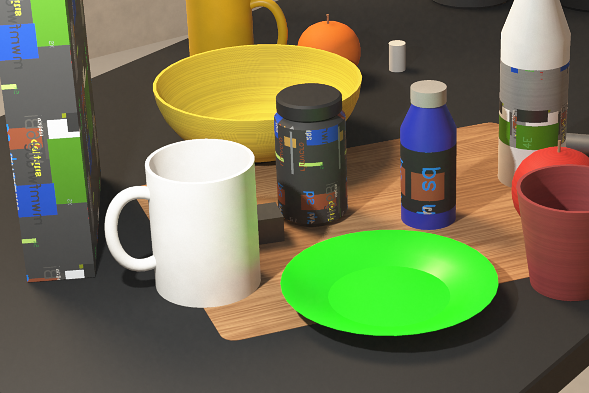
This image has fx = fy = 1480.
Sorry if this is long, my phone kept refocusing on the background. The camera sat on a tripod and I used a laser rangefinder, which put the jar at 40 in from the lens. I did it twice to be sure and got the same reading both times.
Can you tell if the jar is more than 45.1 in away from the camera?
no
